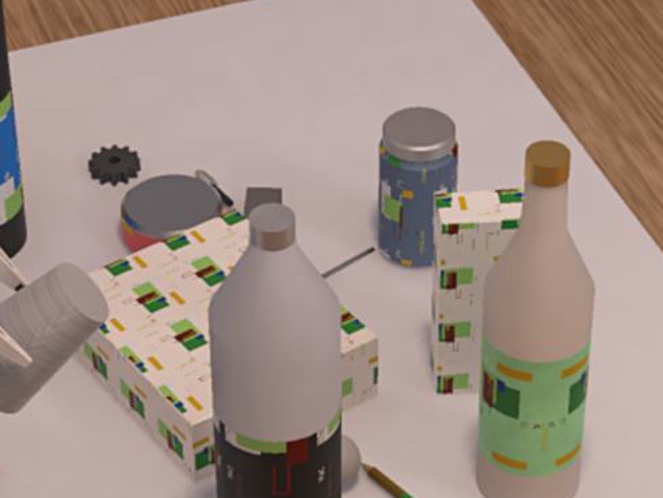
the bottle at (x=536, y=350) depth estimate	1.71 m.
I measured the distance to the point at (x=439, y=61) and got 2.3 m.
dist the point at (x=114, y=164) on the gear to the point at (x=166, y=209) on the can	0.11 m.
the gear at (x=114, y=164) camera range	2.16 m.
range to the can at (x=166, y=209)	2.07 m.
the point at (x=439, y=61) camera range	2.3 m.
